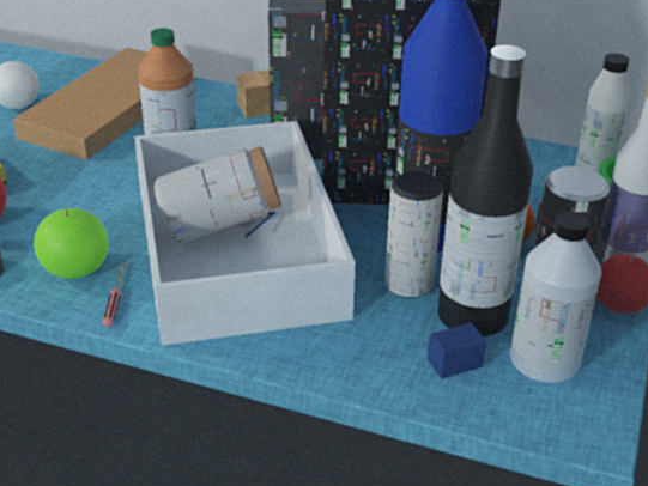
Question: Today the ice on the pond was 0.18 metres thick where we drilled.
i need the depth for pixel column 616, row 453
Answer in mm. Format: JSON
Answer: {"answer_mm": 883}

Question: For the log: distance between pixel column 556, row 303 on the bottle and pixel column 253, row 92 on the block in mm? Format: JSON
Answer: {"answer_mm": 618}

